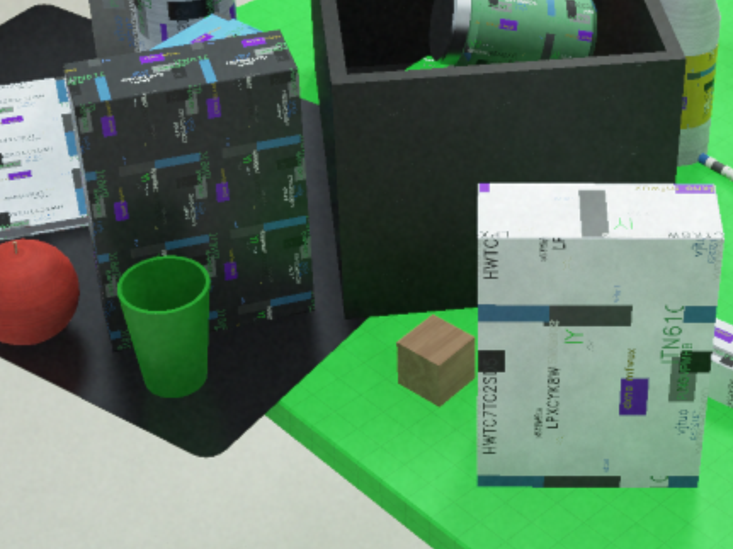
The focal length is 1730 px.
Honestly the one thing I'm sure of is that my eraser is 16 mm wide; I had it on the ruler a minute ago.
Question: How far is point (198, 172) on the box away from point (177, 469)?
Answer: Approximately 1315 mm.

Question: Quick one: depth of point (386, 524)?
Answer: Approximately 2427 mm.

